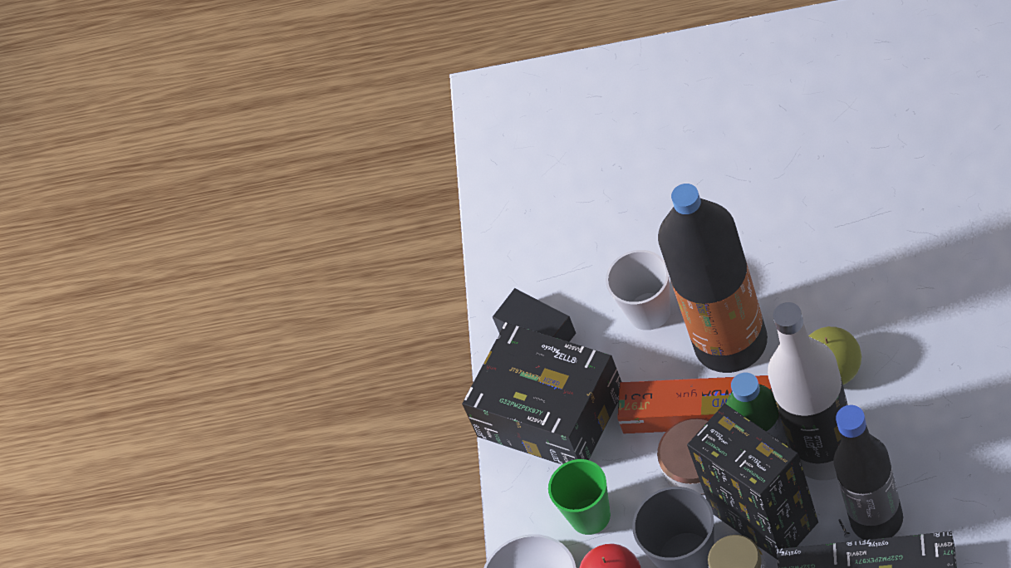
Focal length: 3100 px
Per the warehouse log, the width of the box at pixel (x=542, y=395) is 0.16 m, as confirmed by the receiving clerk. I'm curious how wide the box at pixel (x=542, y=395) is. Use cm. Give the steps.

Real size ≈ 16.0 cm, as given
There's nothing to calculate: the width is 16.0 cm.
